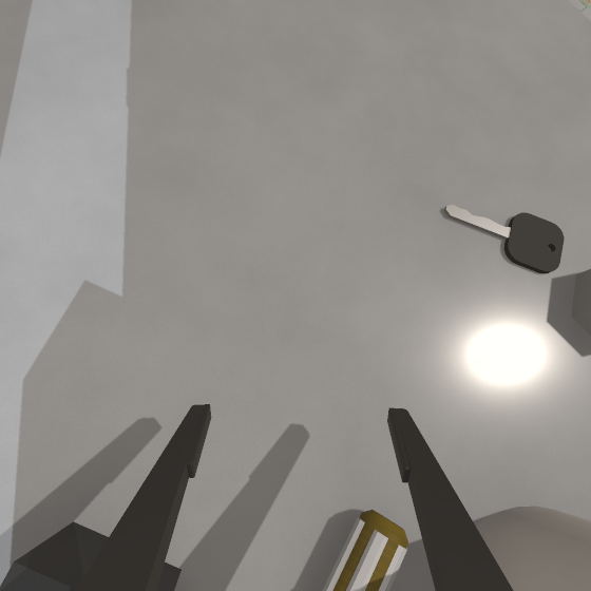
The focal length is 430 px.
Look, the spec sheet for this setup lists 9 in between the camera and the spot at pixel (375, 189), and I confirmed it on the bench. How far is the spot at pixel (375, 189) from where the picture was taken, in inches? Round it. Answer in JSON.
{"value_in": 9}
